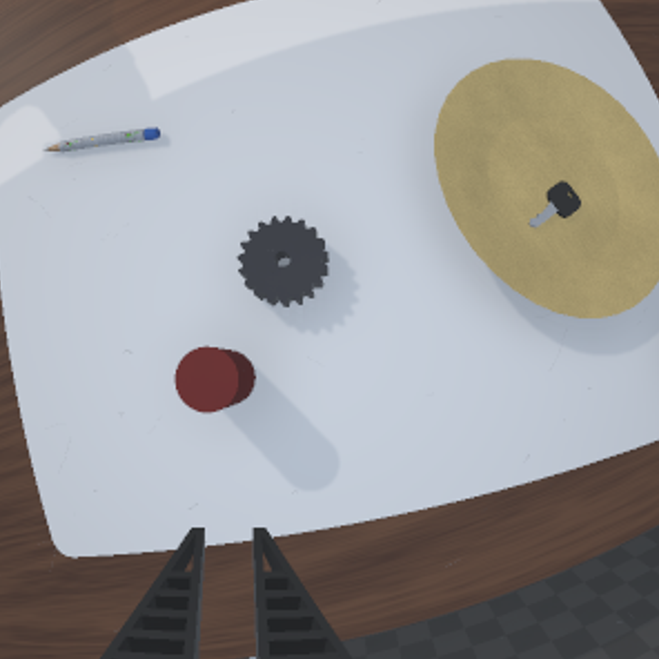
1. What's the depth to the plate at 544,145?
27.8 centimeters
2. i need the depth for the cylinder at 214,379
22.5 centimeters
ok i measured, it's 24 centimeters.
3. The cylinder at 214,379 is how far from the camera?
24 centimeters
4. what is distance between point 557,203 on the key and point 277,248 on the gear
19.7 centimeters
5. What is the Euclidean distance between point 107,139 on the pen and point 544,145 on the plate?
32 centimeters
